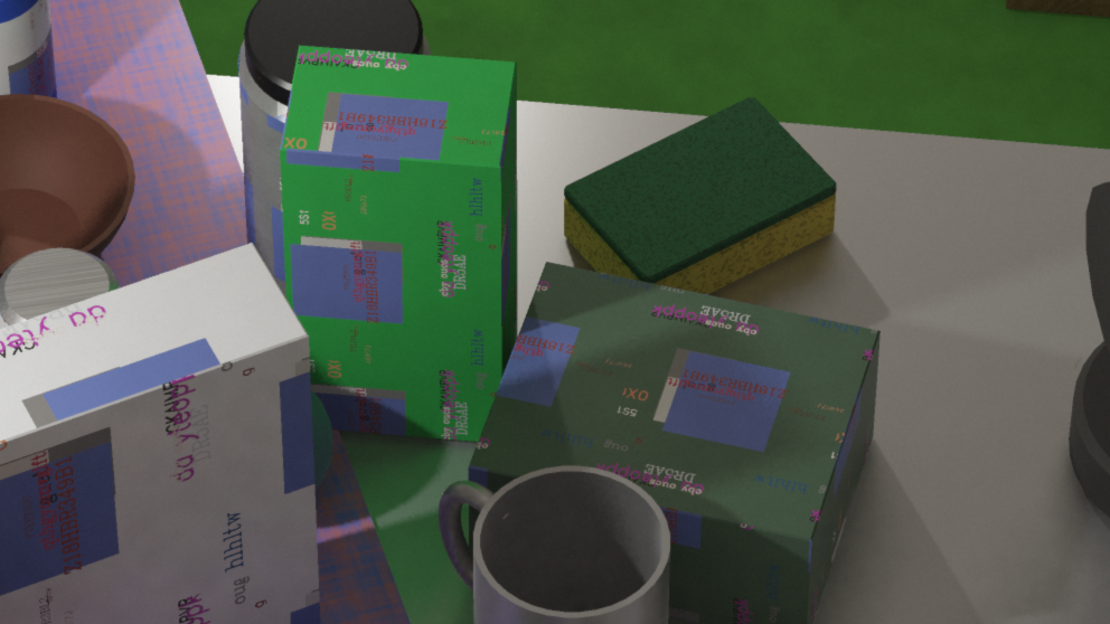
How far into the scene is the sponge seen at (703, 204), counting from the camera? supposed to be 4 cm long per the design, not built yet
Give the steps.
True span ≈ 11.3 cm
Endpoints: (590, 262), (810, 155)
Span in pixels = √((810 - 590)² + (262 - 155)²) = 245 px
Focal length ≈ 5920 px
Distance from the camera = focal length × true span / span in pixels = 5920 × 11.3 / 245 = 273.0 cm
